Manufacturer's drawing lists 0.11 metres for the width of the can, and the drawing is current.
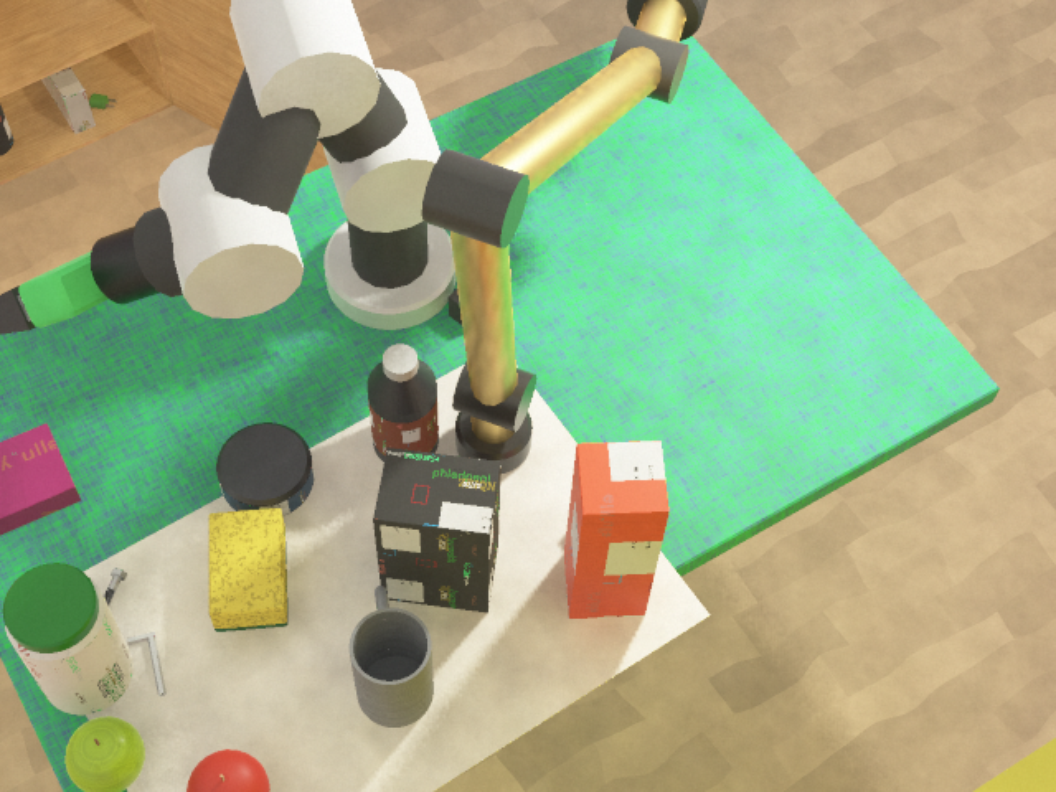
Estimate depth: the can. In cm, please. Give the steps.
Physical size ~ 11.0 cm (given)
Opposite edges: (216, 462), (313, 473)
Size in pixels = sqrt((313 - 216)**2 + (473 - 462)**2) = 98 px
Focal length ~ 1600 px
Depth = focal length * physical size / size in pixels = 1600 * 11.0 / 98 = 179.6 cm
